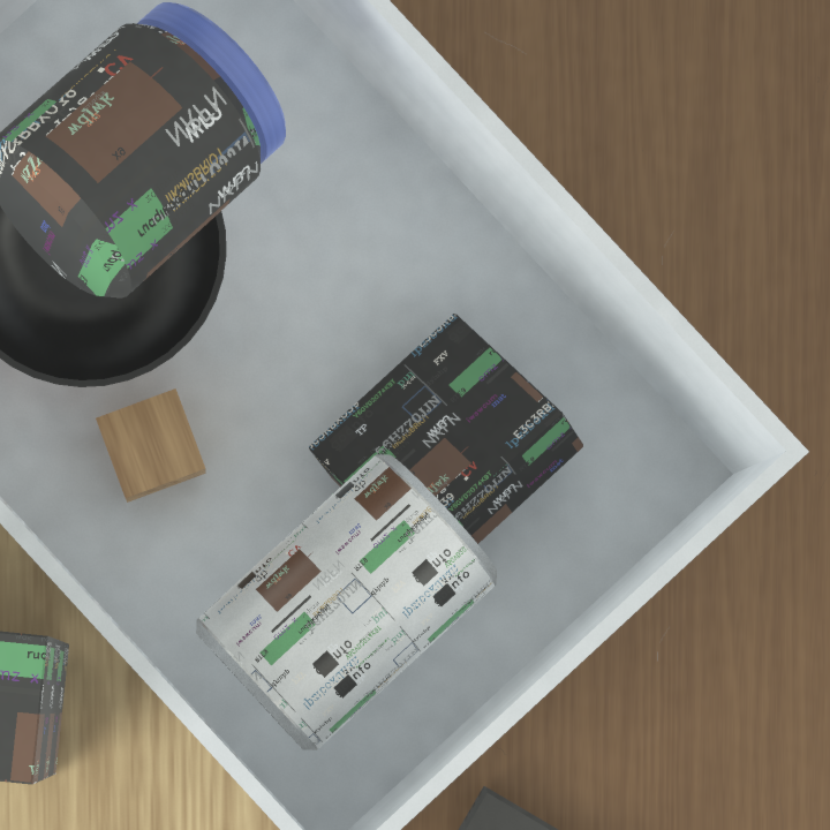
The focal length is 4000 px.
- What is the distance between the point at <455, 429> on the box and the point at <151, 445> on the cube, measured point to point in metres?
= 0.13
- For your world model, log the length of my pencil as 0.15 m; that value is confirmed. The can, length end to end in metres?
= 0.11
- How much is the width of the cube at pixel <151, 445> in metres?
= 0.04
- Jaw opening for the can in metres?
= 0.07
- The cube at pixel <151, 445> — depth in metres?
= 1.74
